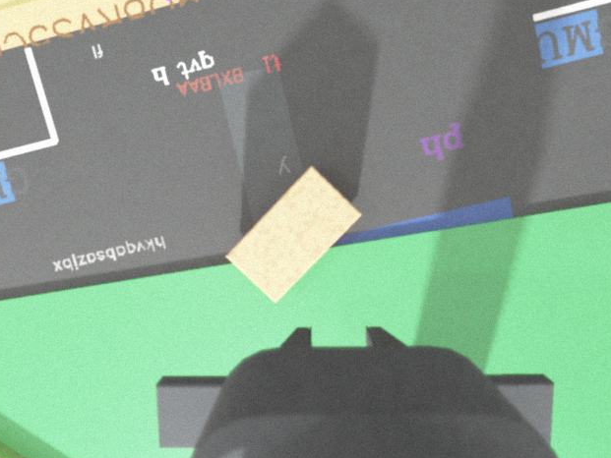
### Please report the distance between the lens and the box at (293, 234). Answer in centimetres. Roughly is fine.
21

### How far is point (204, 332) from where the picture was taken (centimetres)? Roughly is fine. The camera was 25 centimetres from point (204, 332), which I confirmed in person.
25

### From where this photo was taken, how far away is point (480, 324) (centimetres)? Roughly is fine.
24

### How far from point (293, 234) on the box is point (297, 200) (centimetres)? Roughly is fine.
2

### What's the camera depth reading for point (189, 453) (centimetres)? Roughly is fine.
26

